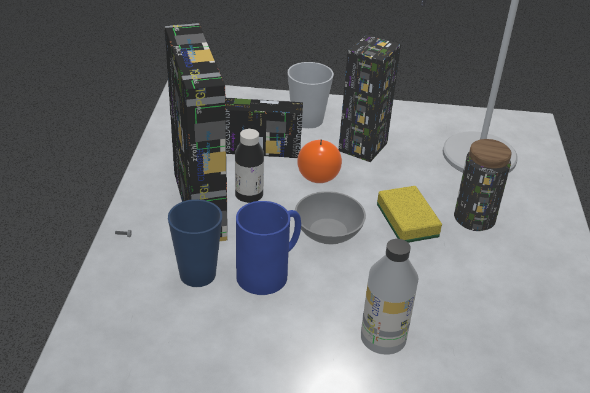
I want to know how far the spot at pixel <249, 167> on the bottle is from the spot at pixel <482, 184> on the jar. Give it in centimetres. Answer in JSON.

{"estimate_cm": 37}

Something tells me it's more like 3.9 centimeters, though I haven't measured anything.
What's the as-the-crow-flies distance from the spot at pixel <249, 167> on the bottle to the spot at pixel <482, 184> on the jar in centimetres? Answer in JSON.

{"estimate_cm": 37}

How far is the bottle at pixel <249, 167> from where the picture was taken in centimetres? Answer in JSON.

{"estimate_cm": 125.3}

